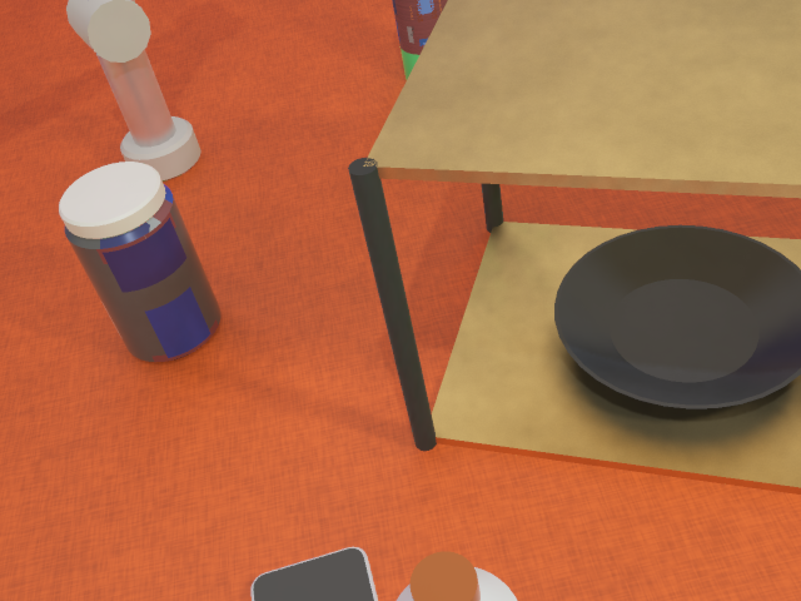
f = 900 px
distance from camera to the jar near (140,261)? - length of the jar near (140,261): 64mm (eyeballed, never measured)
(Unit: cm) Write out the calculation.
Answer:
Actual size: about 15.7 cm
Endpoints: (96, 170), (188, 353)
Size in the image = sqrt((188 - 96)^2 + (353 - 170)^2) = 205 px
Depth = focal length * actual size / size in the image = 900 * 15.7 / 205 = 68.9 cm
